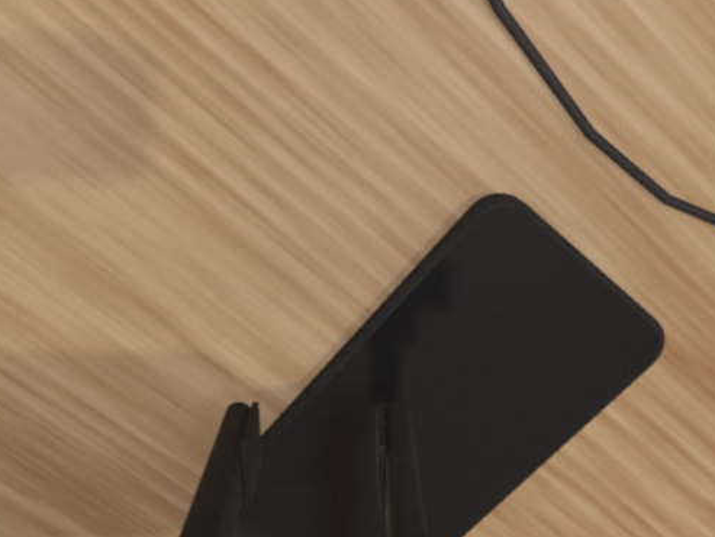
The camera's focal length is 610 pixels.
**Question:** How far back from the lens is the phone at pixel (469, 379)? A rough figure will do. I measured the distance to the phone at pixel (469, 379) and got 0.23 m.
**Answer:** 0.23 m

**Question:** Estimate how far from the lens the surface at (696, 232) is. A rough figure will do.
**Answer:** about 0.22 m

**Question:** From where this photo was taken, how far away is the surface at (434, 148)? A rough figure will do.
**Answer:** about 0.21 m

